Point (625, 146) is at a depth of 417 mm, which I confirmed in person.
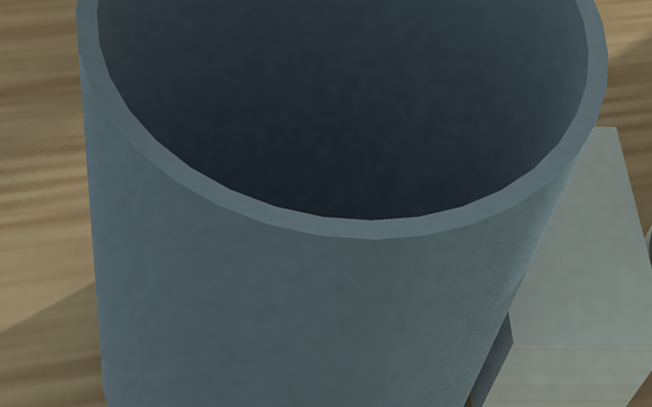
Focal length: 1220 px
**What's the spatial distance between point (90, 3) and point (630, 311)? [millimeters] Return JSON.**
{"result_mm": 167}

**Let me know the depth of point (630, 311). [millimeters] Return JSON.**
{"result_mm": 321}

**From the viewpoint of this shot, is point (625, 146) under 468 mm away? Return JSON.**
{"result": true}

